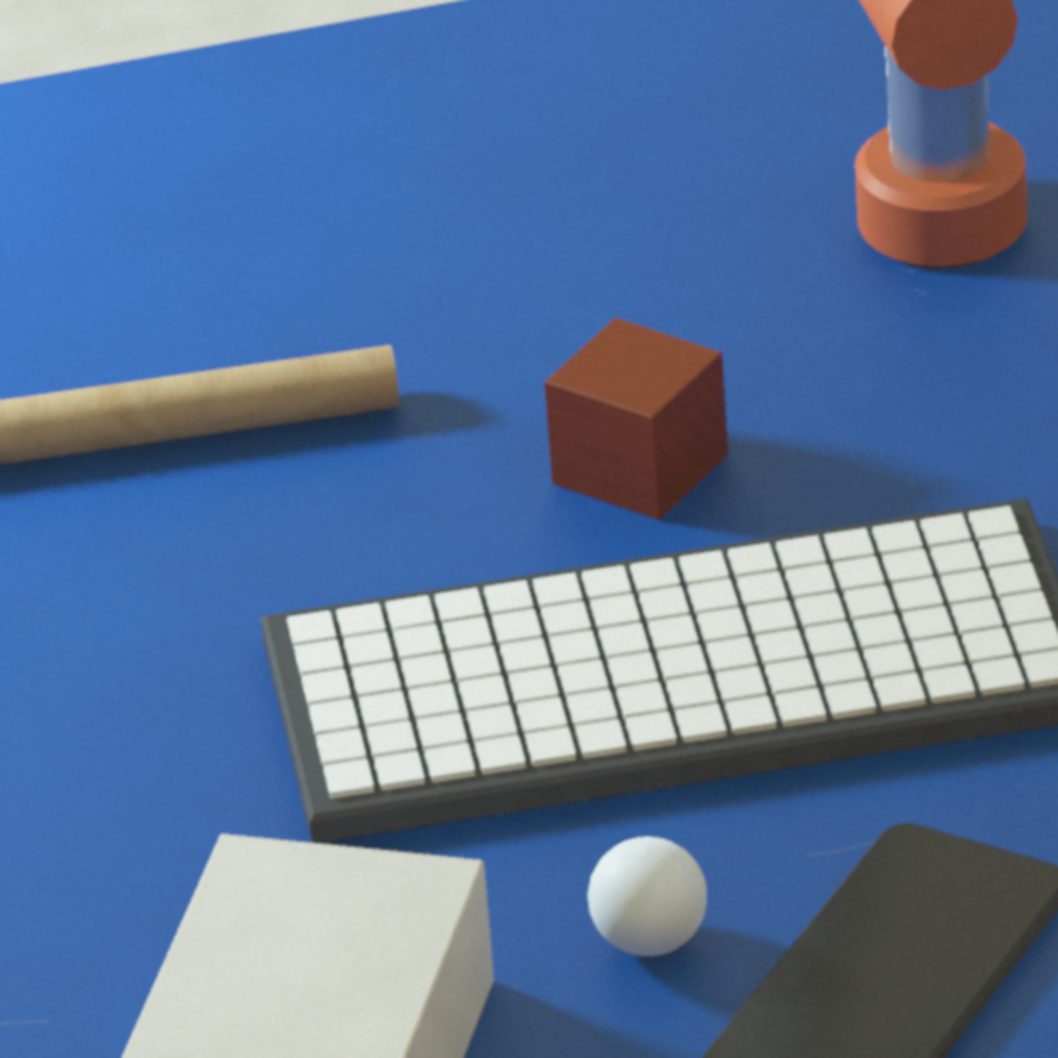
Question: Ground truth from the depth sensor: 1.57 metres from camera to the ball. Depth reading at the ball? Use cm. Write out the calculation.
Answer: Depth = 157.0 cm (from the question)
There's nothing to calculate: the depth is 157.0 cm.
